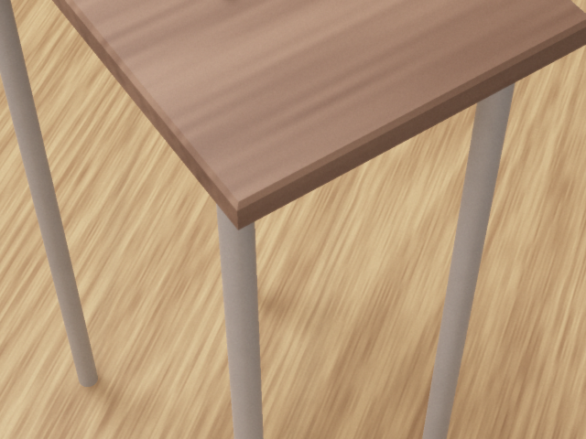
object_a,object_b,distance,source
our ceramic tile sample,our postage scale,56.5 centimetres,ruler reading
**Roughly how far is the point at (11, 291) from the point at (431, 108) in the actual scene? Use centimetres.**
33.7 centimetres.

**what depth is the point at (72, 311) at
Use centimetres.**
49 centimetres.

